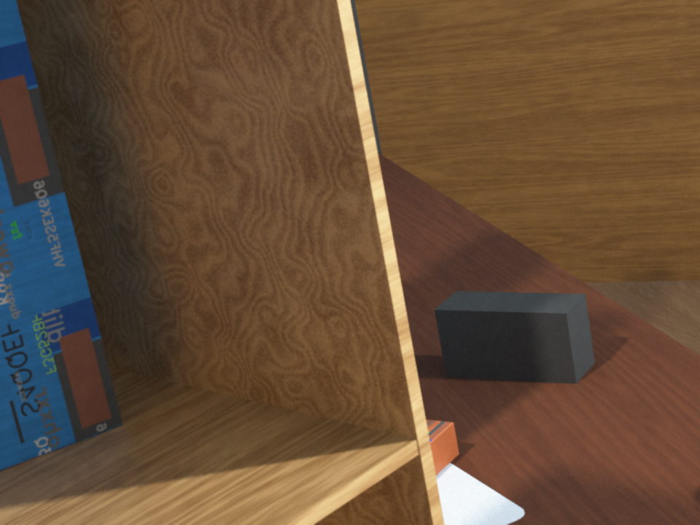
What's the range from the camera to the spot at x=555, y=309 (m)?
about 1.158 metres
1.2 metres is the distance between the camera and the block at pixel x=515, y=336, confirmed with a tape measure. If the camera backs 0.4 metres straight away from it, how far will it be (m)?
1.6 metres
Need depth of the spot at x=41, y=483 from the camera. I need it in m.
about 0.591 metres
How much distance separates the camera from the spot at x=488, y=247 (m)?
about 1.562 metres
